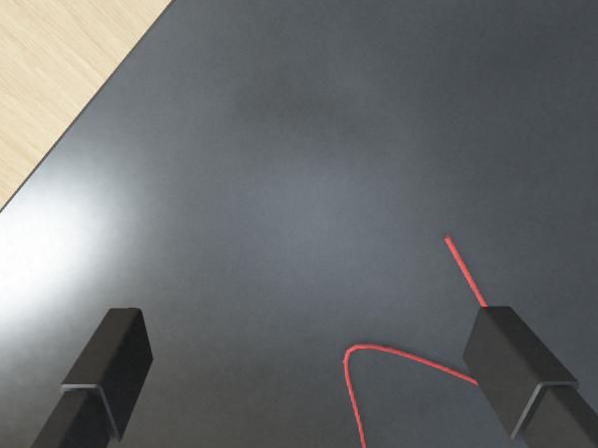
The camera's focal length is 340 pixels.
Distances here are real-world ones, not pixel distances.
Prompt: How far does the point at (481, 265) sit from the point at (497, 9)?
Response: approximately 5.6 in

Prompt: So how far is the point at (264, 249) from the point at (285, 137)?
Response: approximately 2.8 in

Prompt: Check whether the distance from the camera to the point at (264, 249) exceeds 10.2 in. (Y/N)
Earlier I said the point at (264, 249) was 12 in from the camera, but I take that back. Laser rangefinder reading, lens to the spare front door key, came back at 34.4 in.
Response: N

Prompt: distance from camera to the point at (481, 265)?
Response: approximately 8.8 in

